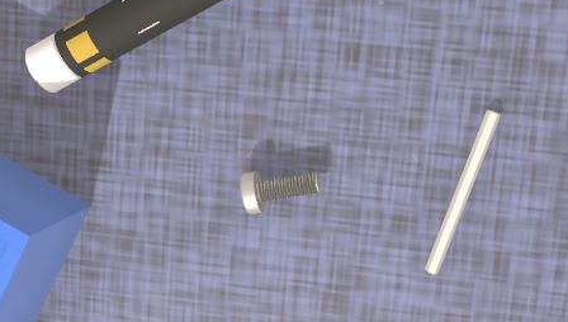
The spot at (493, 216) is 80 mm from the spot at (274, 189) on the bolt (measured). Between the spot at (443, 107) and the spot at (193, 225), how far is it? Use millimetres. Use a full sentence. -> Taking depth into account, the spot at (193, 225) and the spot at (443, 107) are 103 mm apart.
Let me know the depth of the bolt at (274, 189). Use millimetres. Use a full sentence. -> The distance from the camera to the bolt at (274, 189) is 330 mm.
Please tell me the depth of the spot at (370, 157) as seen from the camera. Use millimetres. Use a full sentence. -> In camera coordinates, the spot at (370, 157) has a depth of 334 mm.
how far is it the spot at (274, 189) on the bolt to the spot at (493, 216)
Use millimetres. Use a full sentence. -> In the real scene, the spot at (274, 189) on the bolt and the spot at (493, 216) are separated by 80 mm, point to point.
